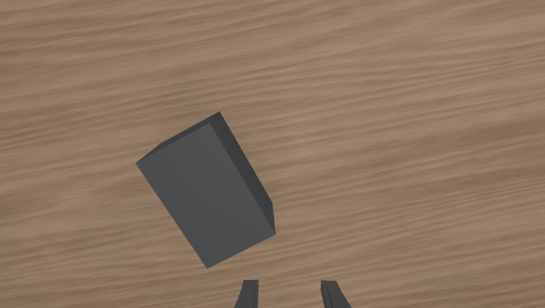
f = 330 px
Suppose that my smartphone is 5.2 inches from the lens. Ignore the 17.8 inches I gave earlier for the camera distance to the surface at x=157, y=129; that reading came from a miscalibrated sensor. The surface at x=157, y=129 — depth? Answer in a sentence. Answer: Relative to the camera, the surface at x=157, y=129 sits at a depth of 7.6 inches.
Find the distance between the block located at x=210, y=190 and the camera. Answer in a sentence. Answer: Measured from the camera, the block located at x=210, y=190 is 6.3 inches away.
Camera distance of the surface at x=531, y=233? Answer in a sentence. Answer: The depth at the surface at x=531, y=233 is 8.7 inches.
